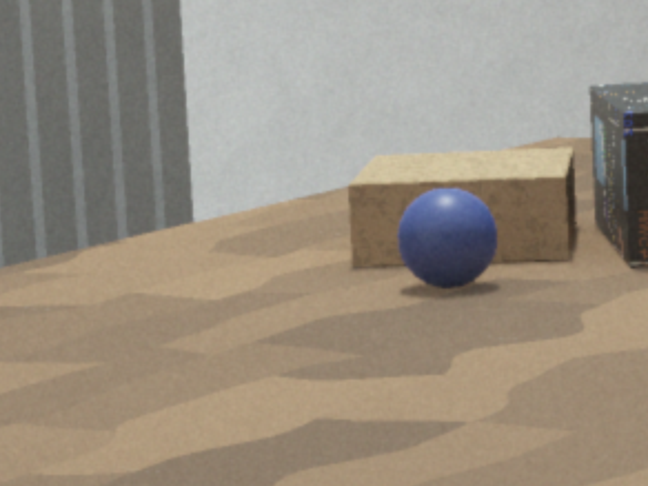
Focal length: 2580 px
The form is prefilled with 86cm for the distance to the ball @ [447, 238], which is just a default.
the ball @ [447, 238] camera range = 100.8cm
